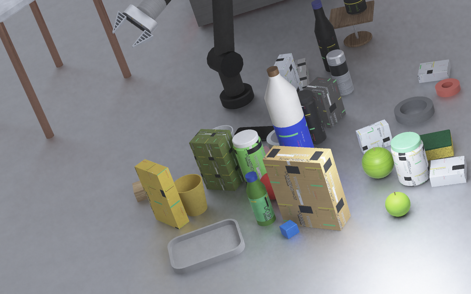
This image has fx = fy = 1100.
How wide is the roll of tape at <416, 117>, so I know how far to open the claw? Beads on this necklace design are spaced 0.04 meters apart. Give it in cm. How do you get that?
Depth ≈ 305.5 cm
Endpoints: (395, 115), (433, 106)
Apparent span = sqrt((433 - 395)^2 + (115 - 106)^2) = 39 px
Actual span = depth * apparent span / focal length = 305.5 * 39 / 1100 = 10.8 cm
